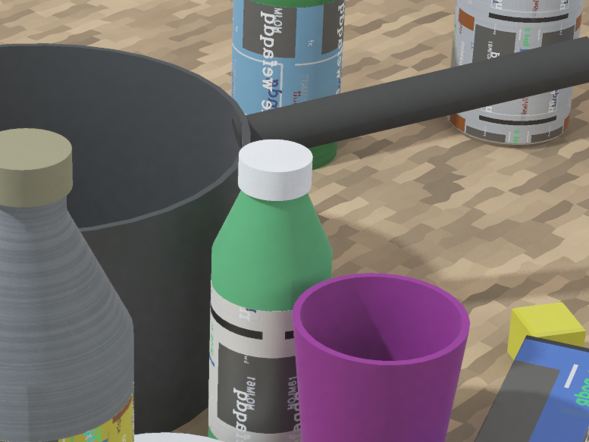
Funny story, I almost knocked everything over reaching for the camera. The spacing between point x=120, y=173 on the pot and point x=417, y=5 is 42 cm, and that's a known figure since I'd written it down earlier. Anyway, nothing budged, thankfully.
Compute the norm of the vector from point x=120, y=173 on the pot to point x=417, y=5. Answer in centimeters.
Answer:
42 cm
